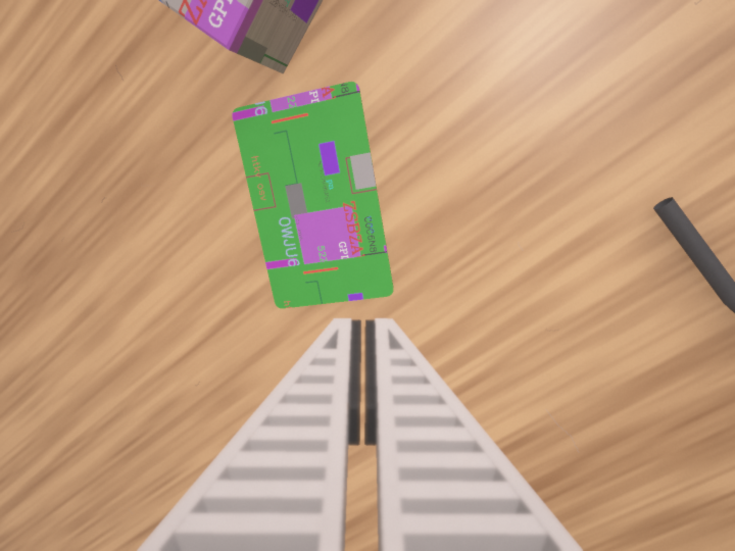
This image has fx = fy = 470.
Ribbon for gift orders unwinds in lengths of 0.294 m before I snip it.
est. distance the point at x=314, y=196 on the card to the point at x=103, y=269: 0.113 m
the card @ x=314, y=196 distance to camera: 0.192 m
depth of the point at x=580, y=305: 0.181 m
